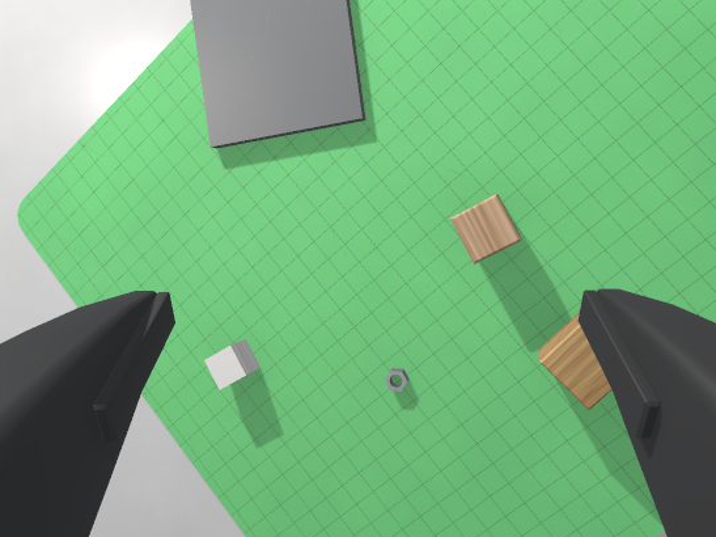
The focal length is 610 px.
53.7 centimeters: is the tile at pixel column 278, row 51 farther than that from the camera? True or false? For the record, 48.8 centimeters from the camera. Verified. false
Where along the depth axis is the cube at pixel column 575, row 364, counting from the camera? 41 centimeters
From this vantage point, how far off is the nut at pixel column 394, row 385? 48.7 centimeters
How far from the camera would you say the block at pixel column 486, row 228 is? 42.7 centimeters
